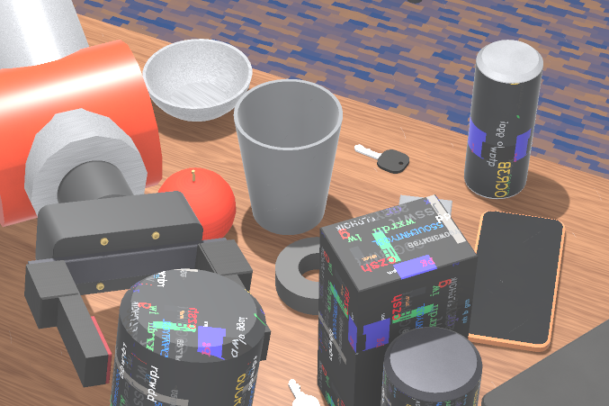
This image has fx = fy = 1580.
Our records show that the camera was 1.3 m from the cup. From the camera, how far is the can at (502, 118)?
1.3 m
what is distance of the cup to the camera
1.3 m
